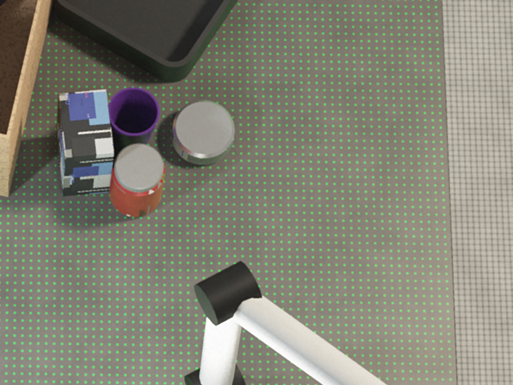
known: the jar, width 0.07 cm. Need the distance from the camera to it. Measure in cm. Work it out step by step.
0.07 cm can't be right, so I'll go by the picture.
Physical size: about 6.9 cm
Edges: (111, 177), (163, 183)
Apparent size = sqrt((163 - 111)^2 + (183 - 177)^2) = 52 px
Focal length: about 2790 px
Distance = focal length * physical size / apparent size = 2790 * 6.9 / 52 = 370.2 cm
